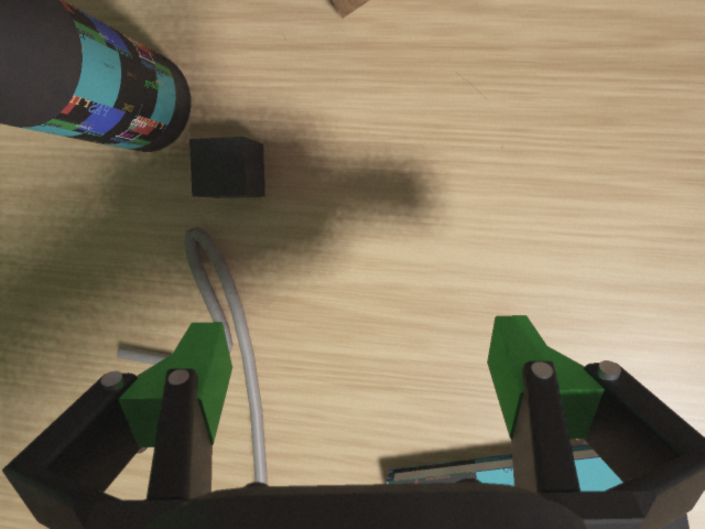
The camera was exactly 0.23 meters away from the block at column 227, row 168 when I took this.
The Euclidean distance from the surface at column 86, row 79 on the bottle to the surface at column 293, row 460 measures 0.191 meters.
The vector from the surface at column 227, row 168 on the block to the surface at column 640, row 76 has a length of 0.178 meters.
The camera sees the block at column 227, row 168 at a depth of 0.23 meters.
